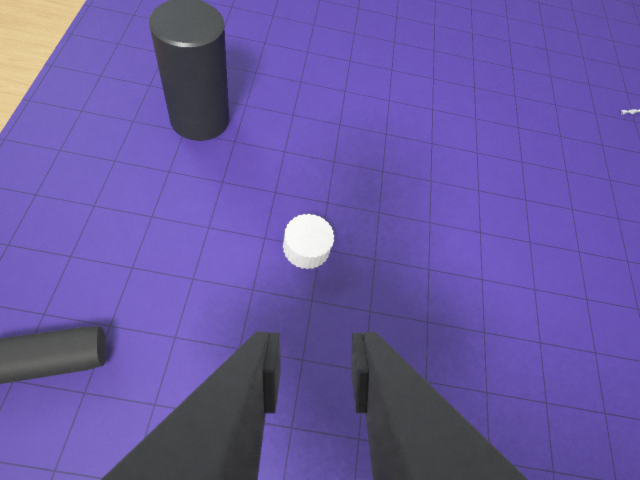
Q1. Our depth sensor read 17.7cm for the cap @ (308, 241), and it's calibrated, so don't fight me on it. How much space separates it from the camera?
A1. The answer is 17.7cm.

